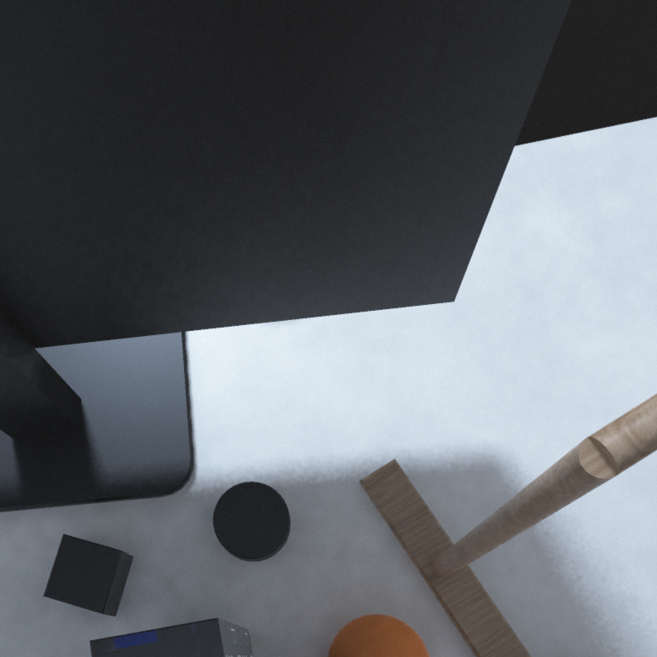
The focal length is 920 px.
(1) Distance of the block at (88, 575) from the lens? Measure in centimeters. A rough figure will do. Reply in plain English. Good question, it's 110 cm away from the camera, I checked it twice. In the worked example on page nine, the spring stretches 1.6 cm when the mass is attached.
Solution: I'll go with the given 110 cm.
